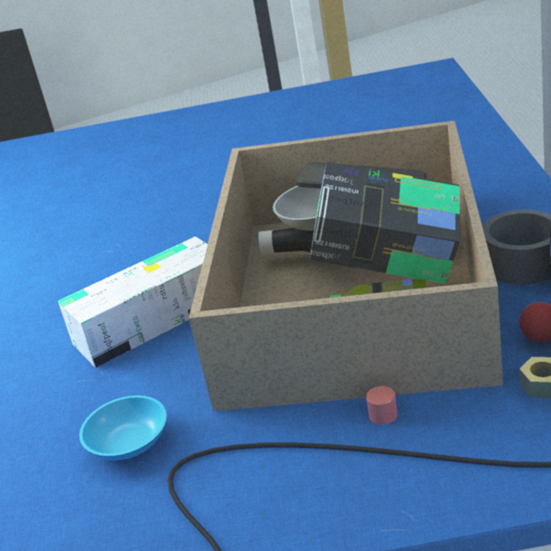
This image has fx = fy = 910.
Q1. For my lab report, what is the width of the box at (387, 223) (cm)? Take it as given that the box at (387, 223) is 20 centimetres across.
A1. 20

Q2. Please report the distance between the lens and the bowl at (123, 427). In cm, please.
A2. 123.9

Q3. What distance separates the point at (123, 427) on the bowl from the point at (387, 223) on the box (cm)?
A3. 45.7

